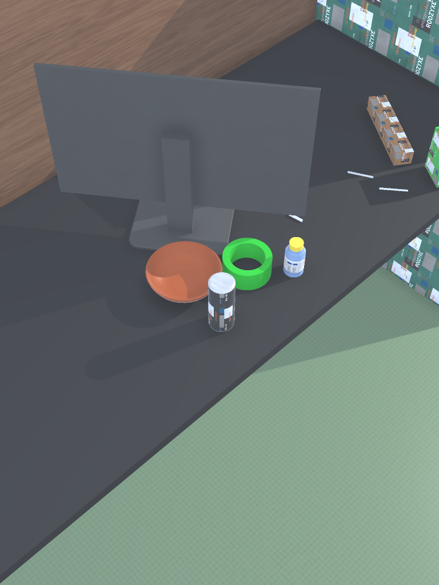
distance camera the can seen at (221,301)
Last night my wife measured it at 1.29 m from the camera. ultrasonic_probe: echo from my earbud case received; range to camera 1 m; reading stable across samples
1.29 m
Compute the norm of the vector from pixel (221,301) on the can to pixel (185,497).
0.73 m
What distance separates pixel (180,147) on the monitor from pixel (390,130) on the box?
0.52 m
